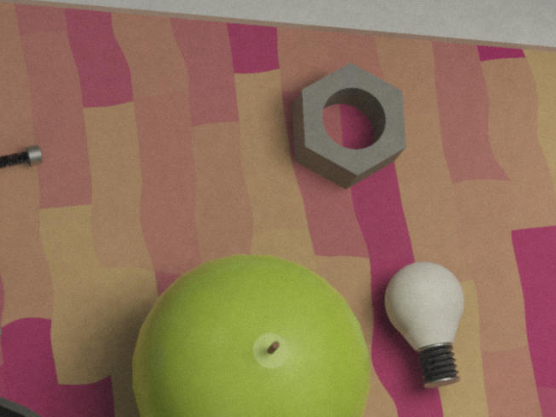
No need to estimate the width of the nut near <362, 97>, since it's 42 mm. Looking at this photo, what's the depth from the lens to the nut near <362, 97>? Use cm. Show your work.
Actual span = 4.2 cm (from the question)
Opposite edges: (296, 97), (399, 154)
Apparent span = sqrt((399 - 296)^2 + (154 - 97)^2) = 118 px
Focal length ≈ 2180 px
Depth = focal length * actual span / apparent span = 2180 * 4.2 / 118 = 77.6 cm
